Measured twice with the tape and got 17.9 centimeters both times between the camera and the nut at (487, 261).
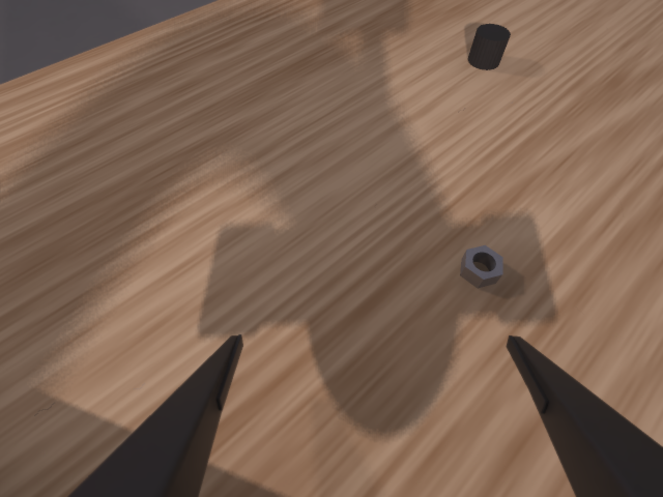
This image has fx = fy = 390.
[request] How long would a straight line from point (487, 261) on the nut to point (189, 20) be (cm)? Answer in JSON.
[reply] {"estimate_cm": 28.5}
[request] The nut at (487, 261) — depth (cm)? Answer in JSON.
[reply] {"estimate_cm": 17.9}
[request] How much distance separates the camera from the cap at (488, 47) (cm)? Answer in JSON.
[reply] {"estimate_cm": 25.5}
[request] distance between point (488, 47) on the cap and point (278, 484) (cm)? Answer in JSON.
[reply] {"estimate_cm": 27.3}
